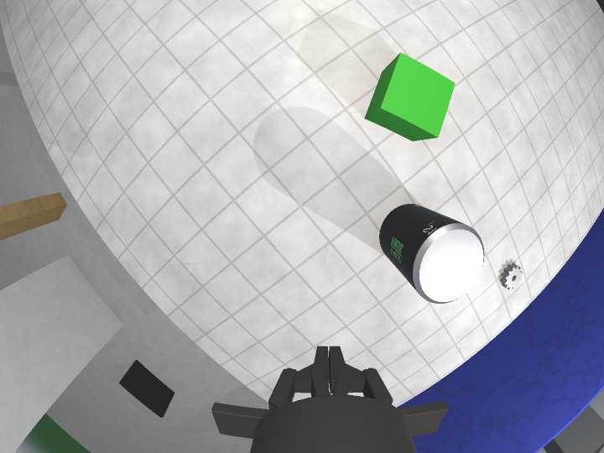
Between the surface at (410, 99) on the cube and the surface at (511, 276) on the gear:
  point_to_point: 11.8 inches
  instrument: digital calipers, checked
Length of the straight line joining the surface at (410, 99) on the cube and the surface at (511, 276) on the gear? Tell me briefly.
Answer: I'll go with the given 11.8 inches.
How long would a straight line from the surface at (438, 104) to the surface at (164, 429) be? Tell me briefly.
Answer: 103.2 inches
